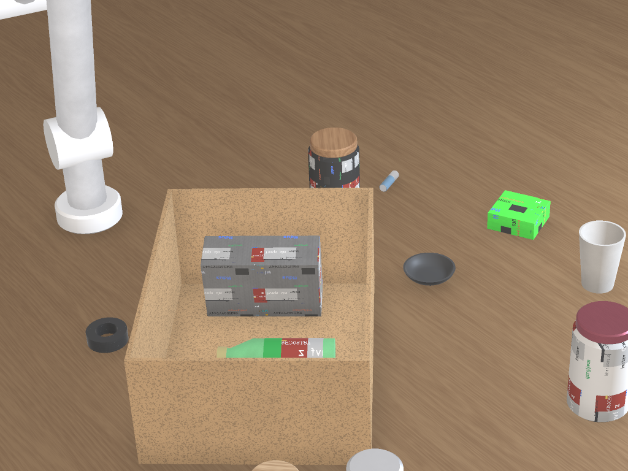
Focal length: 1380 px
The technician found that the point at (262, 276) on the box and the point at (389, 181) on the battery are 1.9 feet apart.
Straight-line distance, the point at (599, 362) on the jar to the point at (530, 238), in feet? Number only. 2
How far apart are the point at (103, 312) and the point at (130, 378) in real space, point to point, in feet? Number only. 1.7
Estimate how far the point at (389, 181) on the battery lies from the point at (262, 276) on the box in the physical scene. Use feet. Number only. 1.9
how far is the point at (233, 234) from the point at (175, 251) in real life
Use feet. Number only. 0.4
